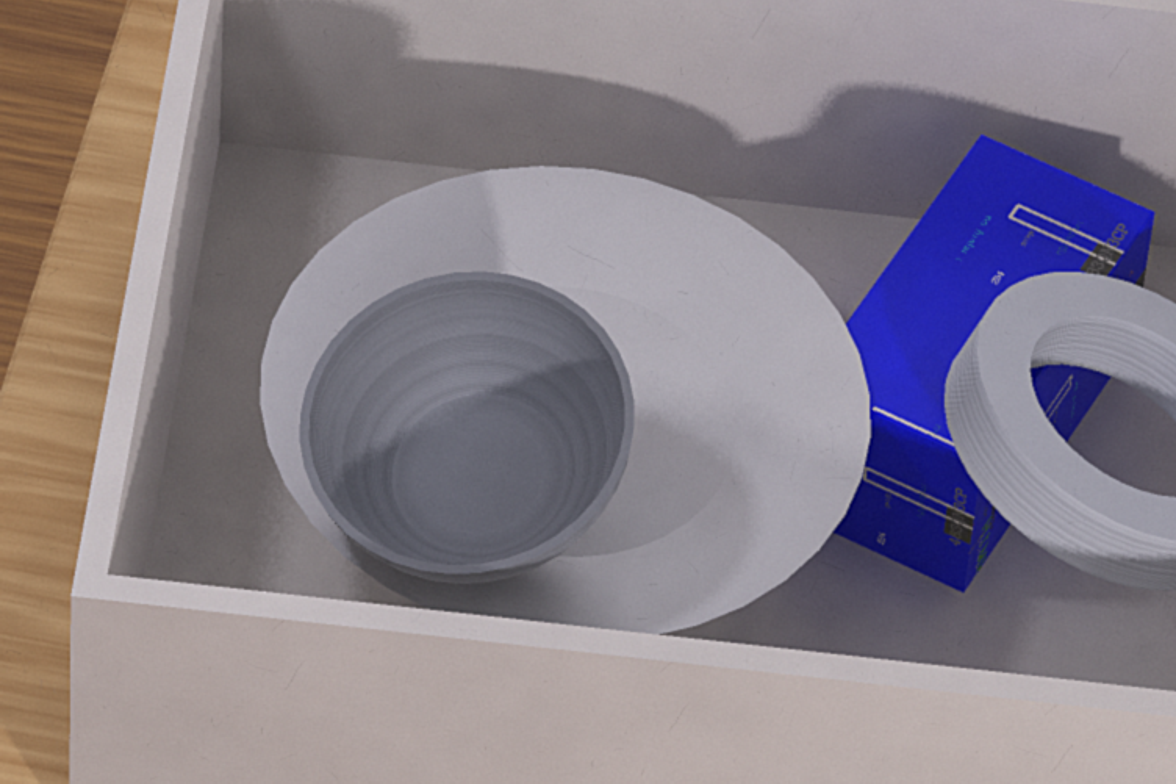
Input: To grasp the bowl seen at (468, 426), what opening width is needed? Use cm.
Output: about 10 cm
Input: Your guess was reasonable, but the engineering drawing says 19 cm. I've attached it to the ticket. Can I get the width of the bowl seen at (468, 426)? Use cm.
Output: 19 cm
